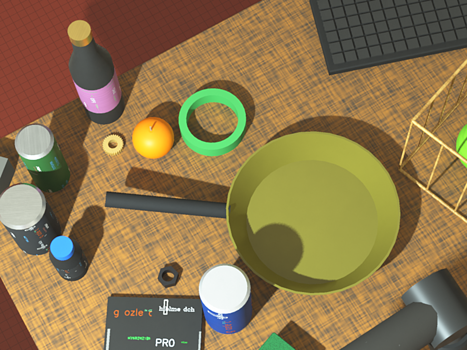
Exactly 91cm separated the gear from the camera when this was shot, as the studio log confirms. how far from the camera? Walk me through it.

Depth ~ 91.0 cm (as stated)
No estimate is needed, so the answer is 91.0 cm.
